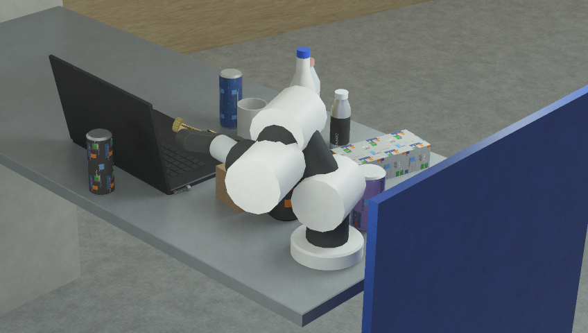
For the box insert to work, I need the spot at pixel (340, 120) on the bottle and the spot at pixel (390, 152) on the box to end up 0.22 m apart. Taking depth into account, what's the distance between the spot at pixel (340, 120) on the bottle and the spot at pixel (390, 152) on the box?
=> Close to 0.16 m.
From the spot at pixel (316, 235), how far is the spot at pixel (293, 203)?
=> Approximately 0.08 m.
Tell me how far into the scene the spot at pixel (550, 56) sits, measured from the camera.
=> Depth: 5.88 m.
